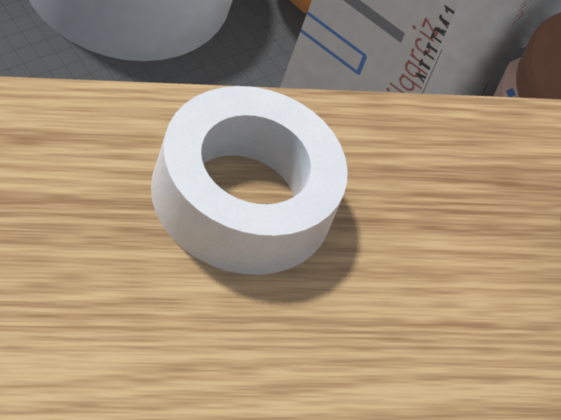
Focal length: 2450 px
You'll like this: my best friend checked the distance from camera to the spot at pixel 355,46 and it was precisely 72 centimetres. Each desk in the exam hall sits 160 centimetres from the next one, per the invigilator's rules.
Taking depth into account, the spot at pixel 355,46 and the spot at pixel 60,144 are 18 centimetres apart.
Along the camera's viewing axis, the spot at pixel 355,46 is 72 centimetres out.
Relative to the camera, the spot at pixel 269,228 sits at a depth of 54 centimetres.
